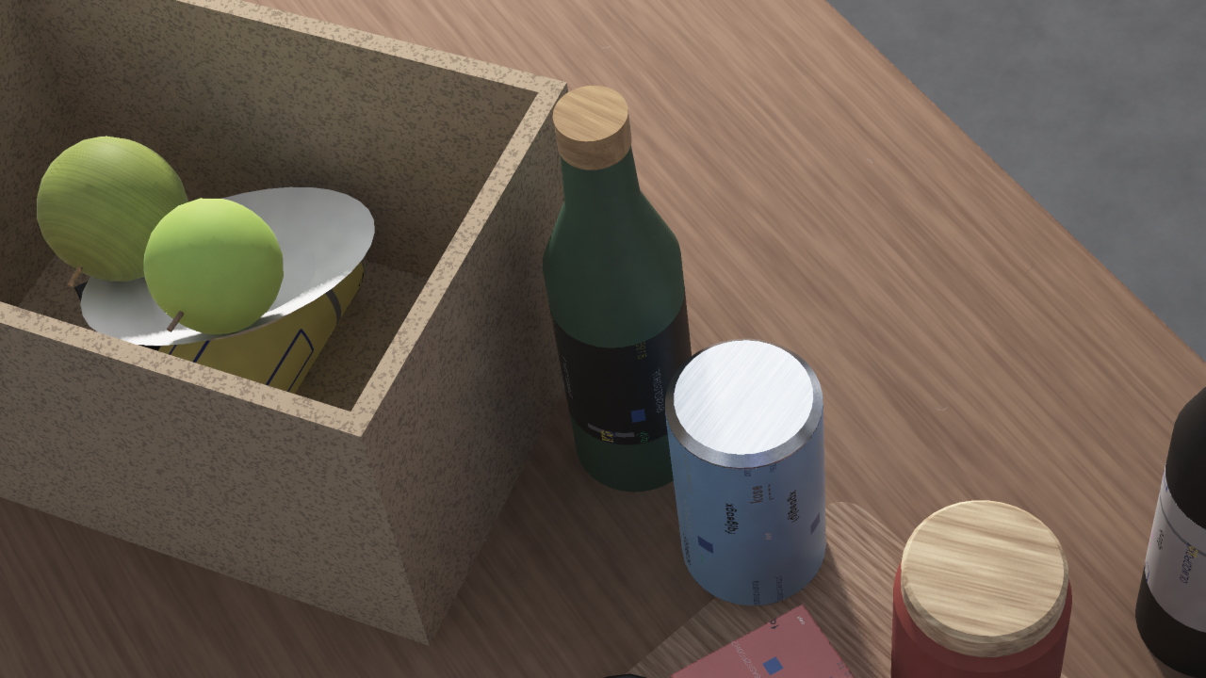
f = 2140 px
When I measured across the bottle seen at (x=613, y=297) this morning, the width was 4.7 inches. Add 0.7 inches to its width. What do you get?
That would be 5.4 inches.
